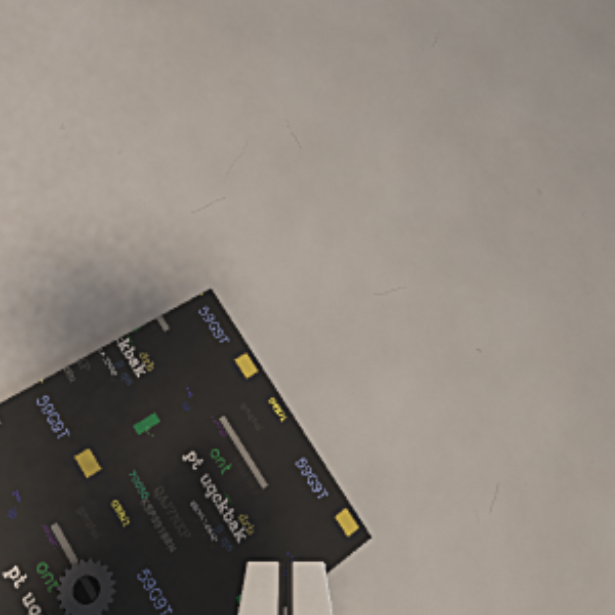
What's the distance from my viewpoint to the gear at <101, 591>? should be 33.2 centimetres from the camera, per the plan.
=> About 37.6 centimetres
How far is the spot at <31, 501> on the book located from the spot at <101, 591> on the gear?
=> About 5.5 centimetres
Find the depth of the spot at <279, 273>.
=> About 48.7 centimetres
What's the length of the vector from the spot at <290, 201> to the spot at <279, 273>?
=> About 5 centimetres
